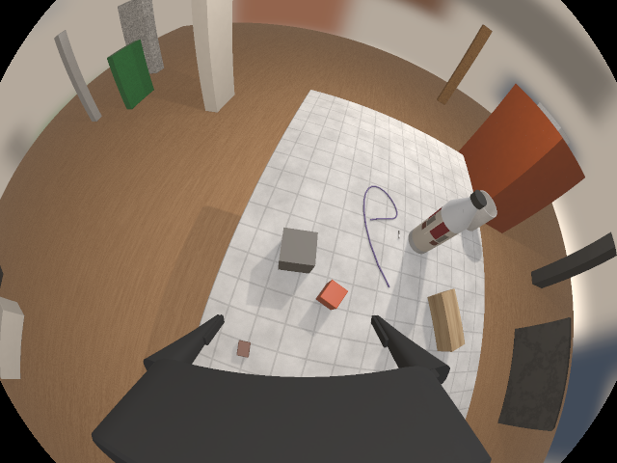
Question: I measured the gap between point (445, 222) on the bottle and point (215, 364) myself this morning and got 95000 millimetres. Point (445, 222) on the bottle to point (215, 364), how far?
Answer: I think there's been a mix-up: it looks like 453 millimetres, not 95000 millimetres.

